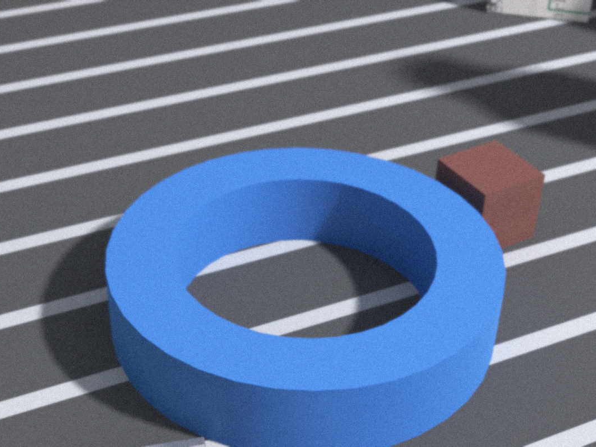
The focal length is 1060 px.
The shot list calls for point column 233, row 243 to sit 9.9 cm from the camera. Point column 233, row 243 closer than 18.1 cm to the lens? no
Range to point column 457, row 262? 30.3 cm
